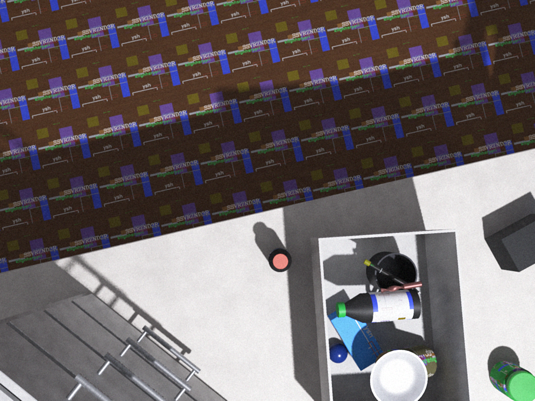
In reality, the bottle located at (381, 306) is 5.6cm wide.
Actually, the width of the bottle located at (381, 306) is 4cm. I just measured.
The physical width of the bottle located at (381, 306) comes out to 4cm.
